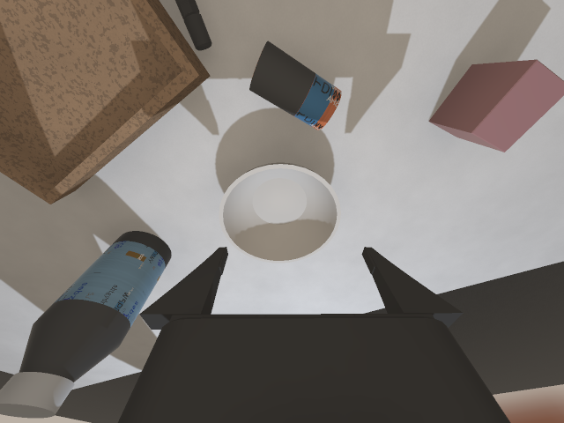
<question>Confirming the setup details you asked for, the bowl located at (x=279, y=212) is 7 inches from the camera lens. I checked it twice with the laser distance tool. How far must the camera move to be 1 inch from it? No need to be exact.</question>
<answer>That comes to 6 inches.</answer>
